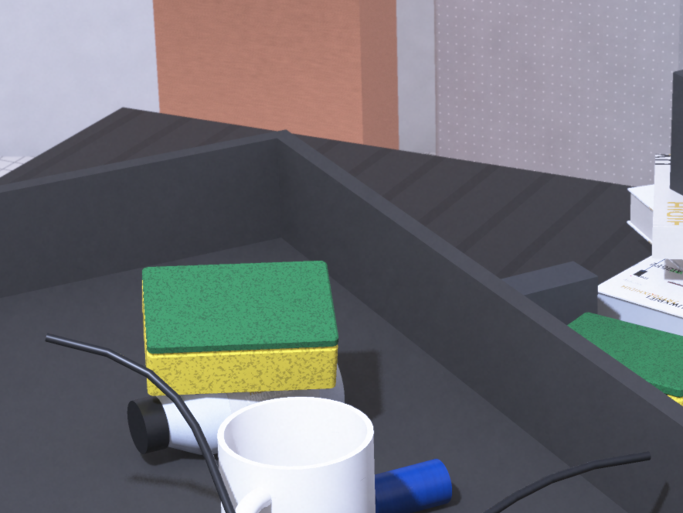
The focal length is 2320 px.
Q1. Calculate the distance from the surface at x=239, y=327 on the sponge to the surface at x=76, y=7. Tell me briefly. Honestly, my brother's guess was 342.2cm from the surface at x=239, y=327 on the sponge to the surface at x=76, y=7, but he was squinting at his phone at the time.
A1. My estimate is 248.5cm.

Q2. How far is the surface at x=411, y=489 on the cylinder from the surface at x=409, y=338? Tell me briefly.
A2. approx 22.3cm

